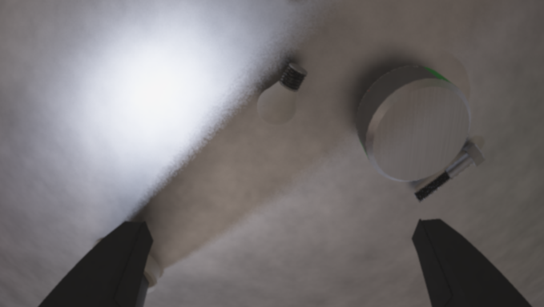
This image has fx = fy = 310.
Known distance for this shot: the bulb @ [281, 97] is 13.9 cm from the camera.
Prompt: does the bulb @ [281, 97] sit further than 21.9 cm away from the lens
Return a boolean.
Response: False

